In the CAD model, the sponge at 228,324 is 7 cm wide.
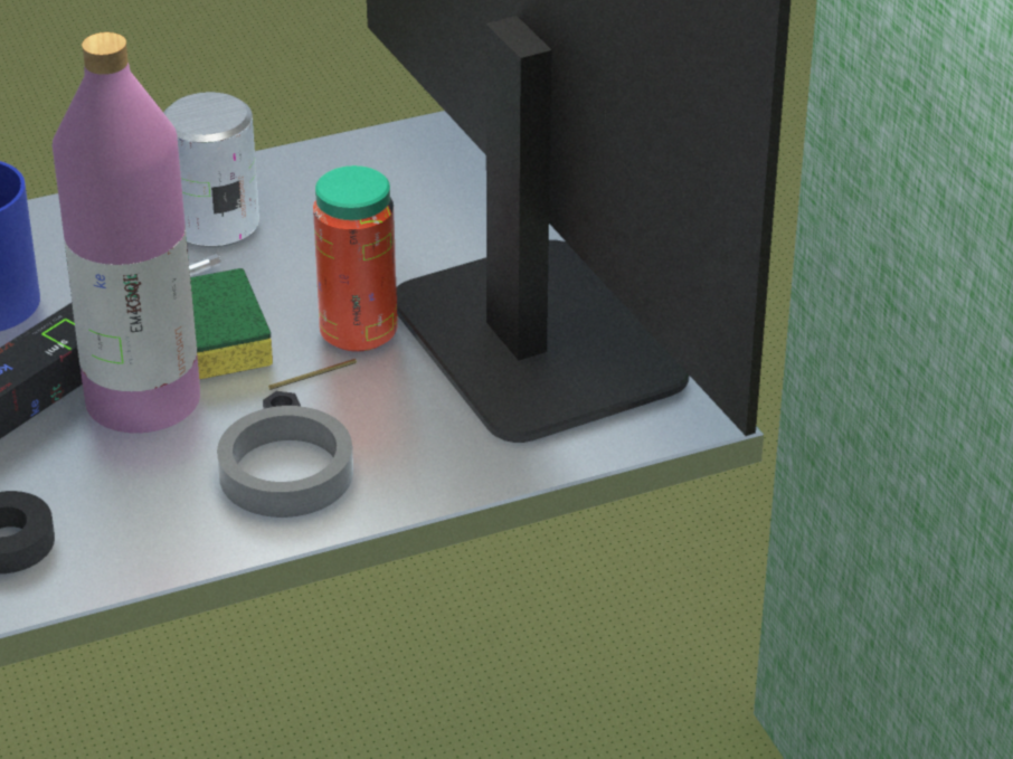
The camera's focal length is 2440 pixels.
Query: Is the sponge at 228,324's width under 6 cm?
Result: no
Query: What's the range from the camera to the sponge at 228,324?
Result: The sponge at 228,324 is at a depth of 246 cm.
